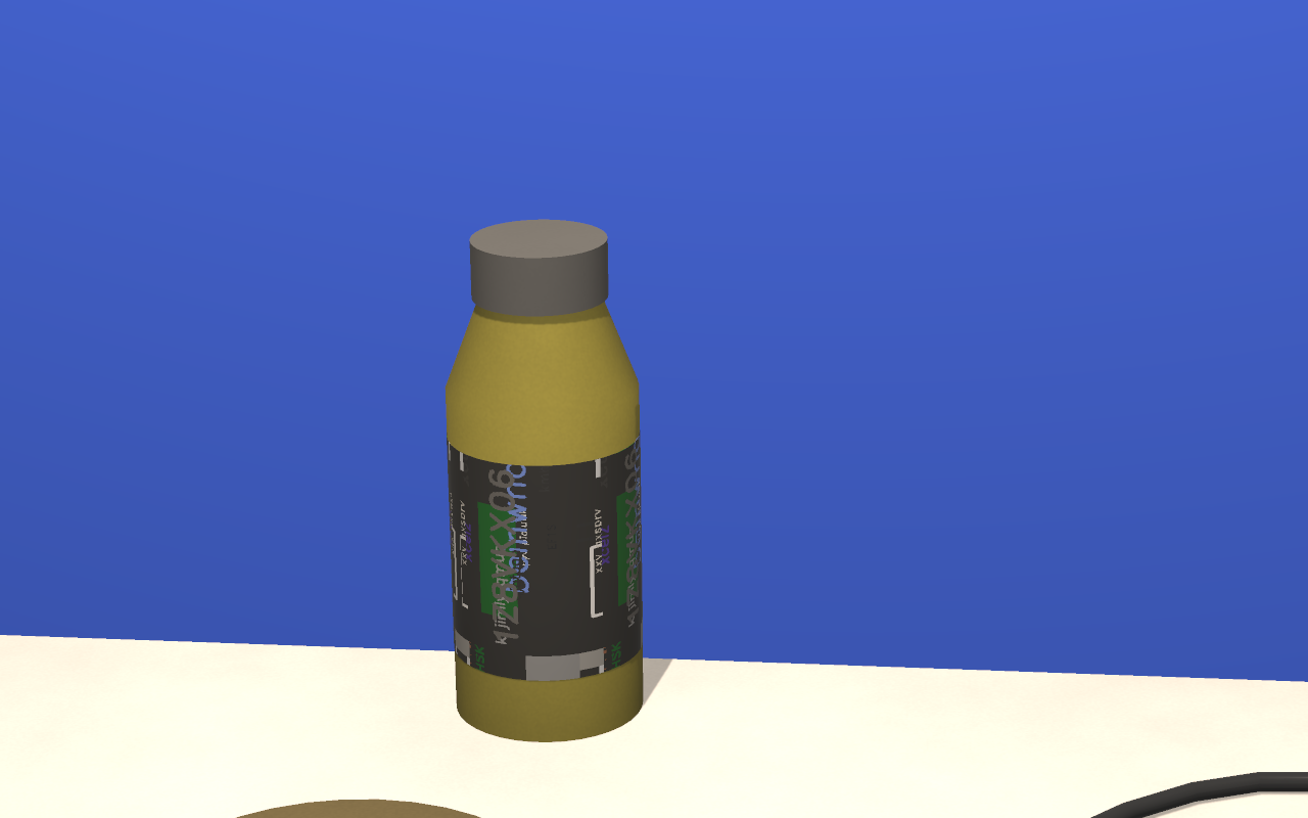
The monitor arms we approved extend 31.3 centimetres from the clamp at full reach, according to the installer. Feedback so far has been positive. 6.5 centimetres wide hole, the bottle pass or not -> yes
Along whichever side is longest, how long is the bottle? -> 11.6 centimetres
